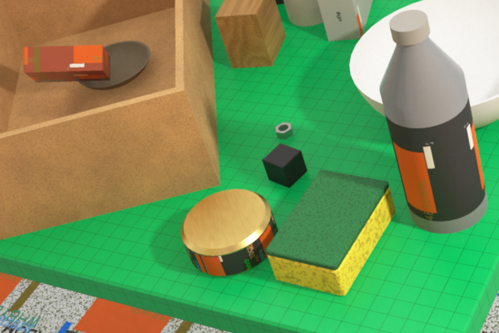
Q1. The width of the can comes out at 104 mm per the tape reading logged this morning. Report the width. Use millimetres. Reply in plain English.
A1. 104 mm, going by the figure you gave.

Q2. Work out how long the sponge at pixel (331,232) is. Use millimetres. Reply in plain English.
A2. 143 mm end to end.

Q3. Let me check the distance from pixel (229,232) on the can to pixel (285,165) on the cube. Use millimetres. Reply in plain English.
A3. It comes to 128 mm.

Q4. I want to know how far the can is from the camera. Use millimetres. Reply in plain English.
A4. 1186 mm.

